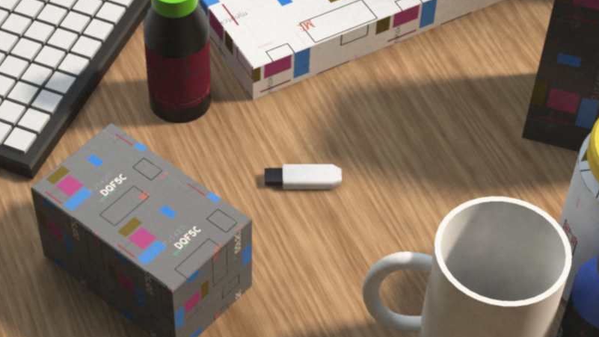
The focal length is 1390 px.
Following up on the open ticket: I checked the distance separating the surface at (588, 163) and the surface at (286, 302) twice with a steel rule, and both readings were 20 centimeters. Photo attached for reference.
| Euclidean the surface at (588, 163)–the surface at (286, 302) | 20 centimeters |
